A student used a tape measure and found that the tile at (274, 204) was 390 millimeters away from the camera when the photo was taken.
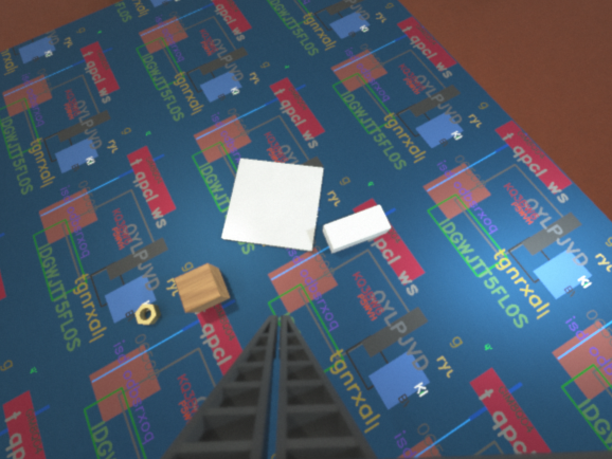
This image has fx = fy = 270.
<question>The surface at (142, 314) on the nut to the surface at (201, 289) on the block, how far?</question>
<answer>102 millimeters.</answer>
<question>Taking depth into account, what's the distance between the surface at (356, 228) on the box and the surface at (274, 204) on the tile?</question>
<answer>121 millimeters.</answer>
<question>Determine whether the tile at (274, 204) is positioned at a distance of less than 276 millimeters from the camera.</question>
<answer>No.</answer>
